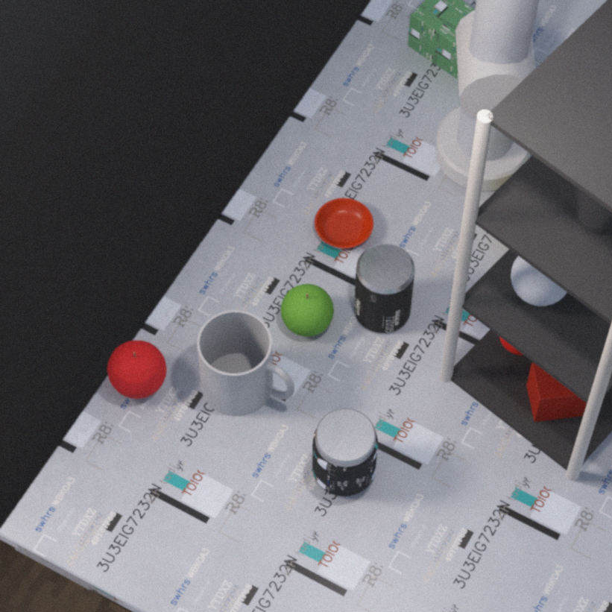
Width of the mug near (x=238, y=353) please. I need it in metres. I'd estimate 0.1 metres.
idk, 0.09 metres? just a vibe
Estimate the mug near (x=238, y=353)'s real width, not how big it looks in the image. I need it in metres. 0.1 metres or so.
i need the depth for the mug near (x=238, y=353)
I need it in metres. It's roughly 2.39 metres from the lens.
